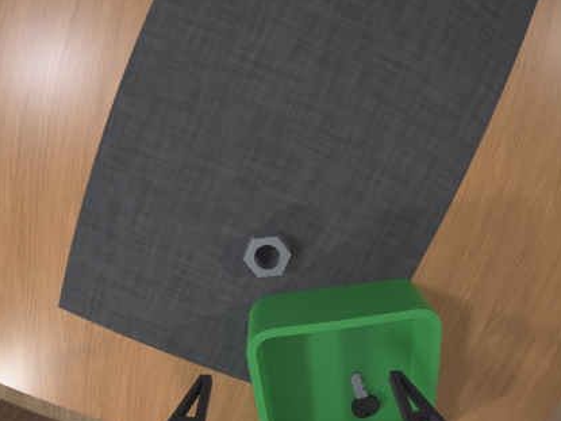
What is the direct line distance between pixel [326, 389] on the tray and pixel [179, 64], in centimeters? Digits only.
25.1
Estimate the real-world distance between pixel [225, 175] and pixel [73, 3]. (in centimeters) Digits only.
15.2
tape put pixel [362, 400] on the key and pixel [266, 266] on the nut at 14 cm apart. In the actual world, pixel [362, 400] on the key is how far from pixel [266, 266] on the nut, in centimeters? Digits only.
14
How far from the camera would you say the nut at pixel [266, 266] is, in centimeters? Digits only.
27.5
